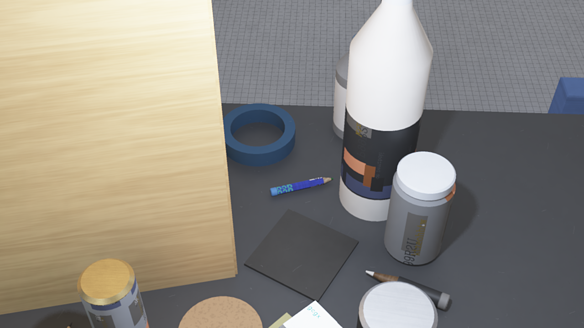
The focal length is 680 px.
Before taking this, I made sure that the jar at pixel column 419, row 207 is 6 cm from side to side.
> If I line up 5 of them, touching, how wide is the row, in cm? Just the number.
30
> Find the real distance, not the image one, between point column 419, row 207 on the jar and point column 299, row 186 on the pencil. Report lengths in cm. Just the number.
18.4
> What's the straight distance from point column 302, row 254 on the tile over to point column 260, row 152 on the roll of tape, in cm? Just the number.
15
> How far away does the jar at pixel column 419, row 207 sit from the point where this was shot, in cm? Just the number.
66.5
